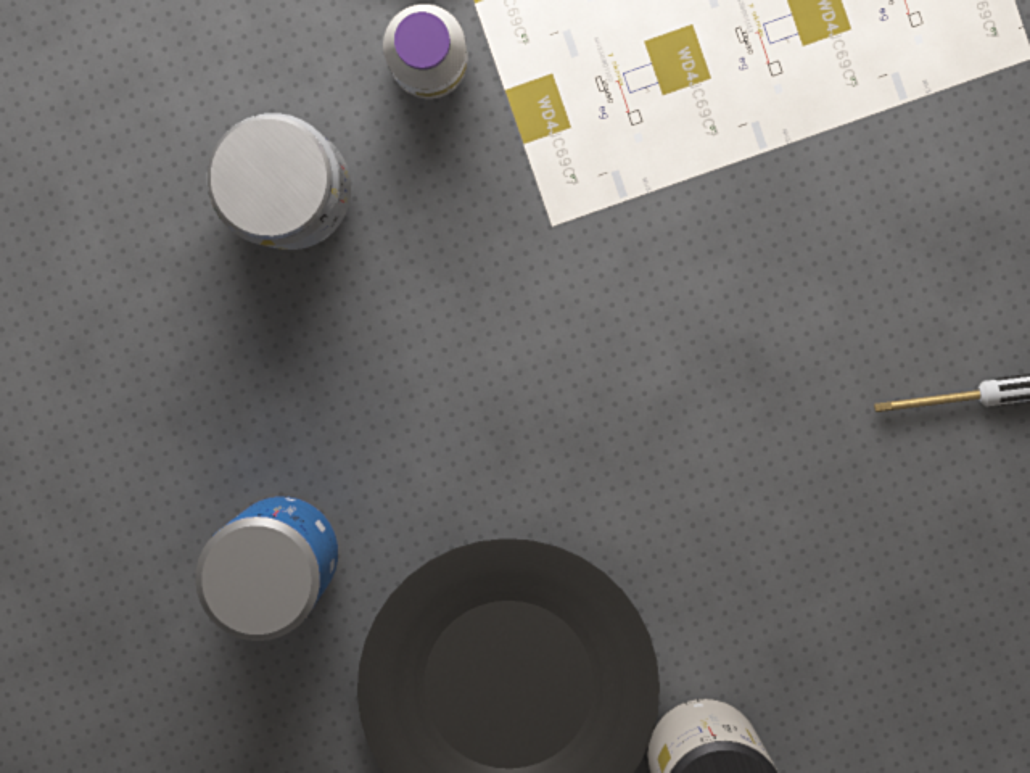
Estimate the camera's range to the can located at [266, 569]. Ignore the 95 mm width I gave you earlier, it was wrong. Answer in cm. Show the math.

Physical size ≈ 6.3 cm
Endpoints: (225, 525), (309, 609)
Size in pixels = √((309 - 225)² + (609 - 525)²) = 119 px
Focal length ≈ 2030 px
Distance from the camera = focal length × physical size / size in pixels = 2030 × 6.3 / 119 = 107.5 cm
